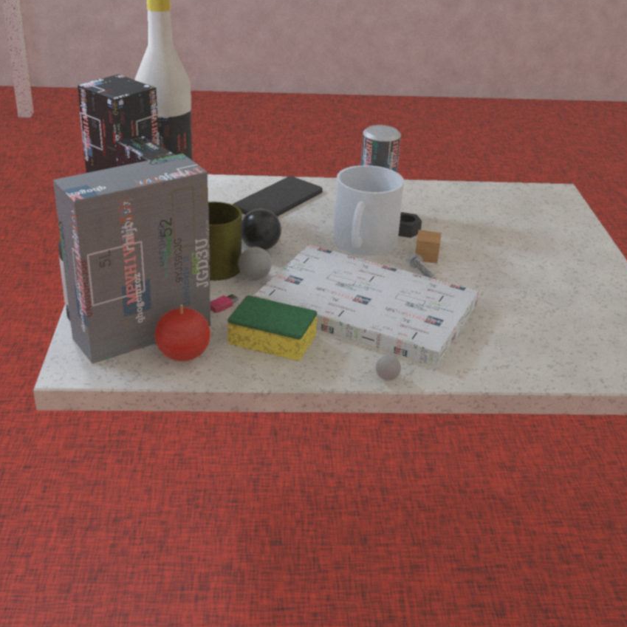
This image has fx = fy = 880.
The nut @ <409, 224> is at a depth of 1.239 m.
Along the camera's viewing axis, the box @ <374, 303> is 1.059 m out.
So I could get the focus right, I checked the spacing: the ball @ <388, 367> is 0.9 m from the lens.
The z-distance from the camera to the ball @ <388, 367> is 0.9 m.
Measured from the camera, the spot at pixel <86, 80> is 3.373 m away.
